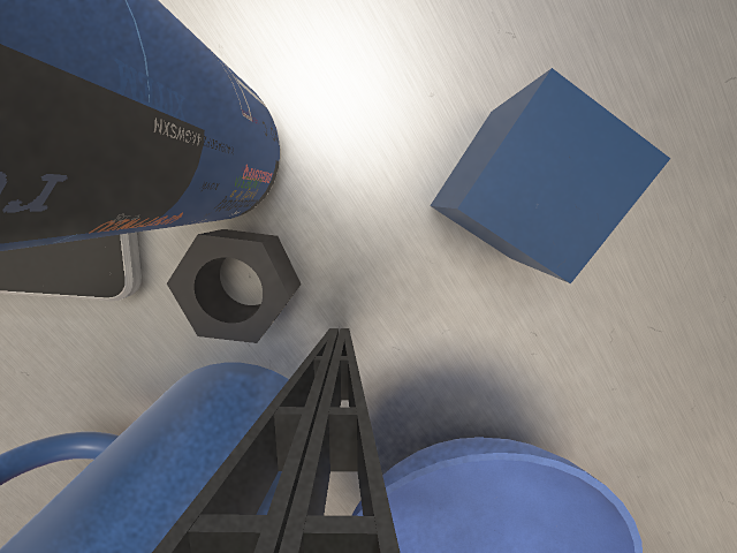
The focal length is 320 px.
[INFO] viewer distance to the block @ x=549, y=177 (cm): 9
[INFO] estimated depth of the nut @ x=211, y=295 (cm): 13
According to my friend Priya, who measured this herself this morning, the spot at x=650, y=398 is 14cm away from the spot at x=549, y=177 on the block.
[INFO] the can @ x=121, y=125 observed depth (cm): 5
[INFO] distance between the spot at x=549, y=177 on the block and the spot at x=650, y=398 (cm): 14
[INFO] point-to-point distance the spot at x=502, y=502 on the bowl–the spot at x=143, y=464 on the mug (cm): 17
